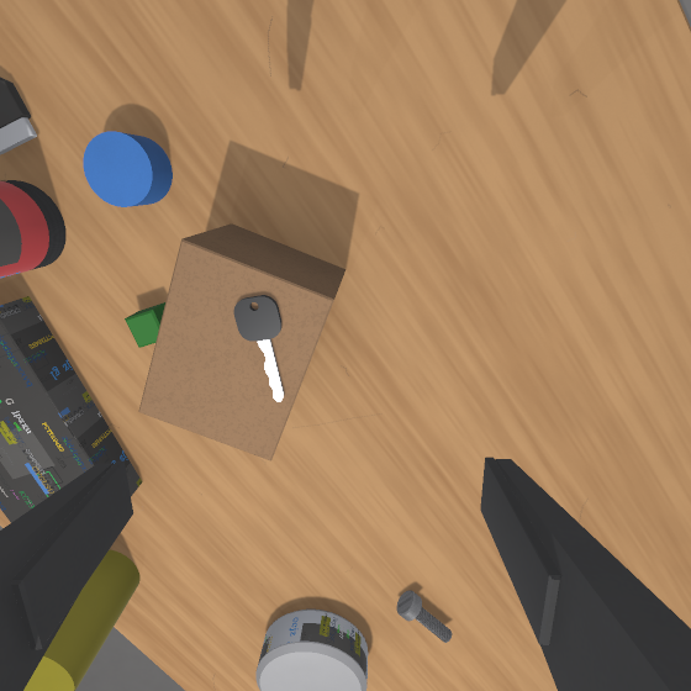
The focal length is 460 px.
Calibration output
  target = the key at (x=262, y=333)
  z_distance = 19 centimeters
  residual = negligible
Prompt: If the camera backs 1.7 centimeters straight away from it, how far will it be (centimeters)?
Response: It works out to 20.7 centimeters.

